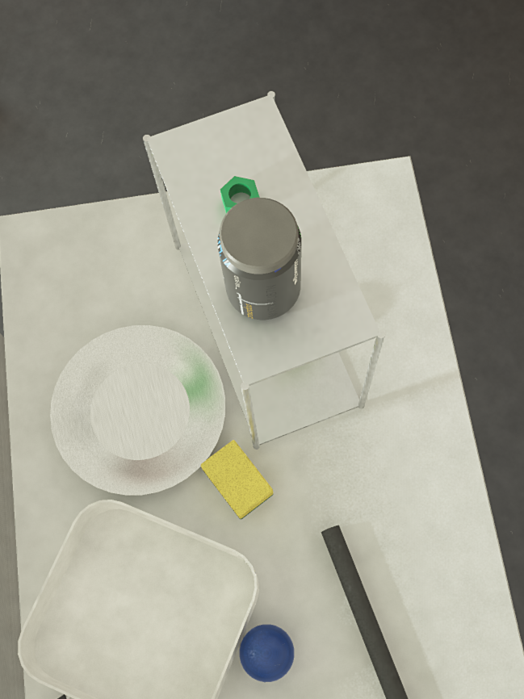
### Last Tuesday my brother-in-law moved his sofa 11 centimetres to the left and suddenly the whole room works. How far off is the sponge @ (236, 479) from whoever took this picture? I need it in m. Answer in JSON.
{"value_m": 1.125}

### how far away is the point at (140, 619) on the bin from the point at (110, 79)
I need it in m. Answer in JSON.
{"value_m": 1.549}

